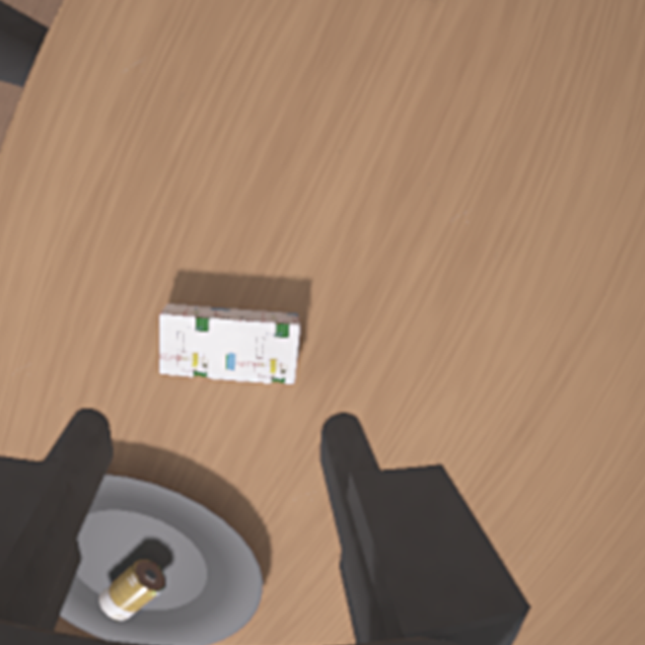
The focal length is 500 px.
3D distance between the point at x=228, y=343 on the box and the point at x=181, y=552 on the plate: 207 mm
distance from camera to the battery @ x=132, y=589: 360 mm
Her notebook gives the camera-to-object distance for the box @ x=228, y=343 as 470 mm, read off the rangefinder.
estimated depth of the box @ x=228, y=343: 470 mm
